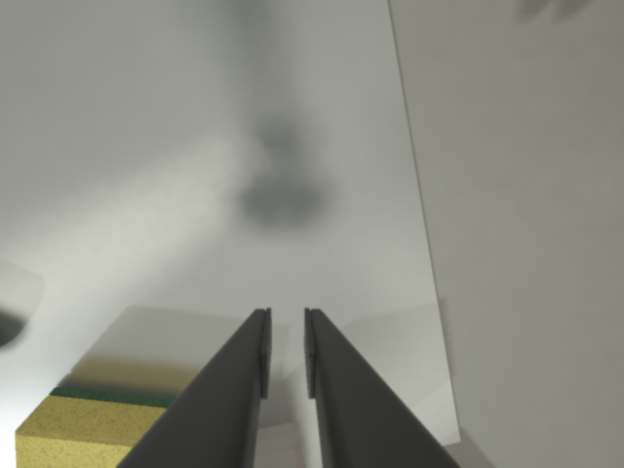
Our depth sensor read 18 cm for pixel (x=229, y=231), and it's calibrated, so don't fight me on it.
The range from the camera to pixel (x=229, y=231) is 18 cm.
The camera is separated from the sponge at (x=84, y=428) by 17.1 cm.
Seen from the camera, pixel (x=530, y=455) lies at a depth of 23.9 cm.
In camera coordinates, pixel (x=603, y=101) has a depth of 18.2 cm.
